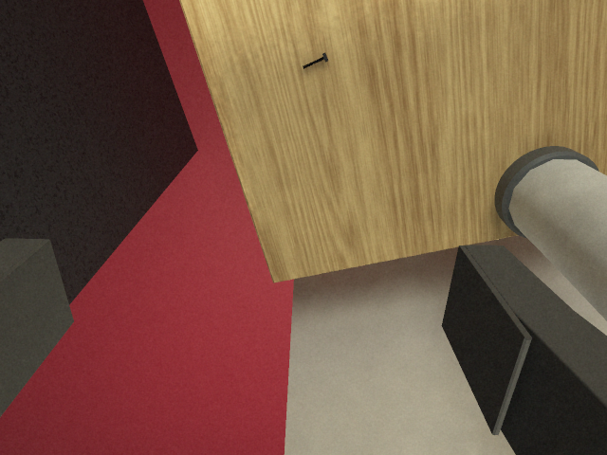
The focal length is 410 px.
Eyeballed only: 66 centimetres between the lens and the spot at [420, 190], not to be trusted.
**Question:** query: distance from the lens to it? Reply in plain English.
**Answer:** The camera is 39.7 centimetres from the spot at [420, 190].

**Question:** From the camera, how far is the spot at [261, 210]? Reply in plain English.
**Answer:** It's roughly 40.9 centimetres from the lens.

